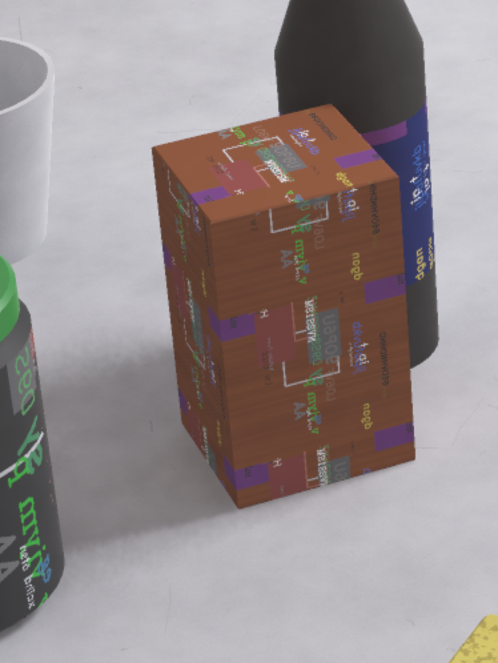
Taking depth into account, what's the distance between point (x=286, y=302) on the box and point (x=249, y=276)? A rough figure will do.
Around 2 centimetres.

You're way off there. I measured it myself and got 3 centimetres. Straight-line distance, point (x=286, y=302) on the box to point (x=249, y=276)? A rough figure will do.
No need to estimate: it's 3 centimetres.

